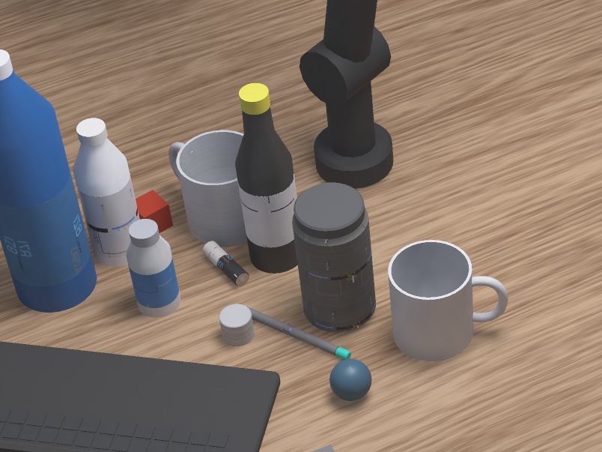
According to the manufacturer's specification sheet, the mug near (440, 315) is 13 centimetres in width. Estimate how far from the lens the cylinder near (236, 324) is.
about 190 centimetres
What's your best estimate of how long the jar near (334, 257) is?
about 18 centimetres
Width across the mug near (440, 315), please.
13 centimetres
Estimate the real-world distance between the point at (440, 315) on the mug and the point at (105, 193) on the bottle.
about 42 centimetres
